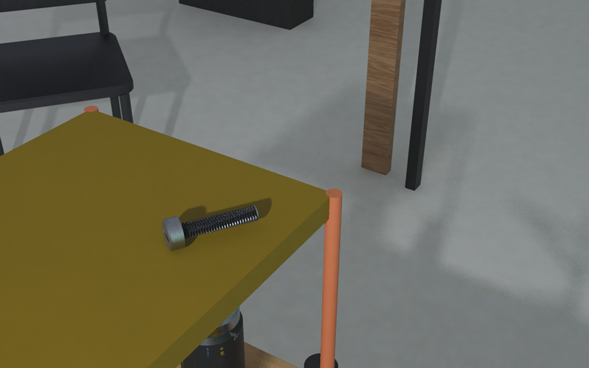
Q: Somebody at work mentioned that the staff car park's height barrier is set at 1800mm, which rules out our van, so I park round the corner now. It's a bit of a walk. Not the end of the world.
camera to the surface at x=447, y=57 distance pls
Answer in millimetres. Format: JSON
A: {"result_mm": 3248}
